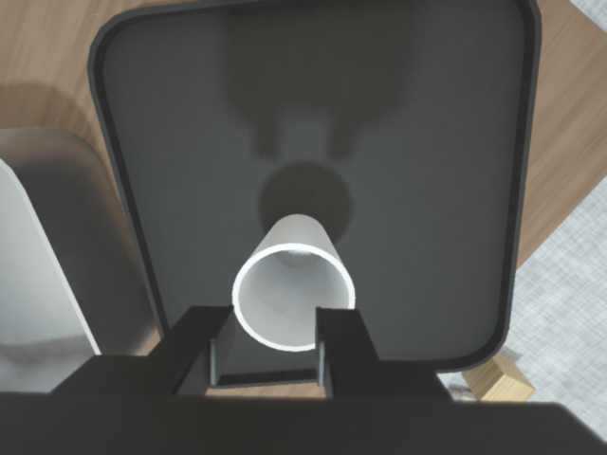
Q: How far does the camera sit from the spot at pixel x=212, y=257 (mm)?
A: ~270 mm
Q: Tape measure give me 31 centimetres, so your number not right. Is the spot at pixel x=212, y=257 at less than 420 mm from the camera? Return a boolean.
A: true
